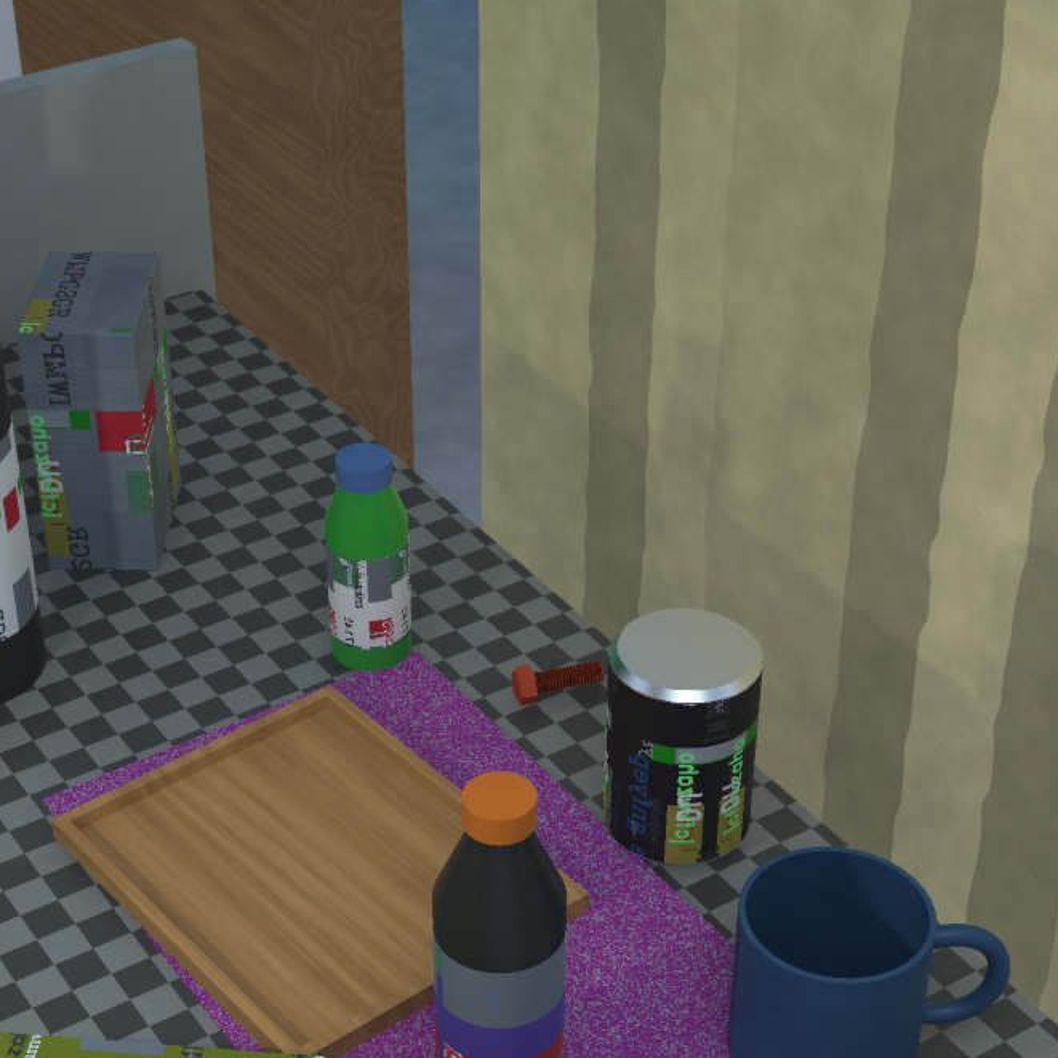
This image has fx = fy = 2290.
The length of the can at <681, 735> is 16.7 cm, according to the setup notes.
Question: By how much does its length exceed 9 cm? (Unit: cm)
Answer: 7.7 cm

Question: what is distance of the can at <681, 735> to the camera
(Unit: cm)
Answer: 143.1 cm

